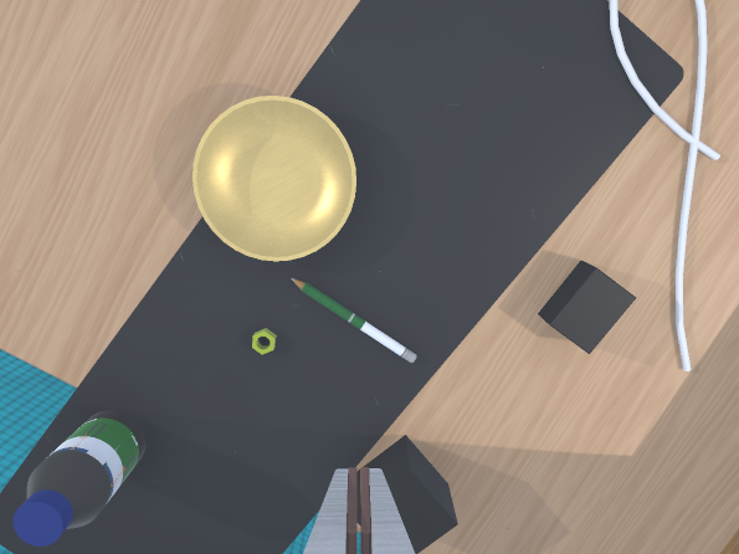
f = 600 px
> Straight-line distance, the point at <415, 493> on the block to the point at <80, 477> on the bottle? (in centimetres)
22.2 cm.
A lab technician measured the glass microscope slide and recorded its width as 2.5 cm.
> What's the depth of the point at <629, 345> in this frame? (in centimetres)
45.8 cm.
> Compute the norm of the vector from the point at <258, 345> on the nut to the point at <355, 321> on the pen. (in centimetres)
7.5 cm.
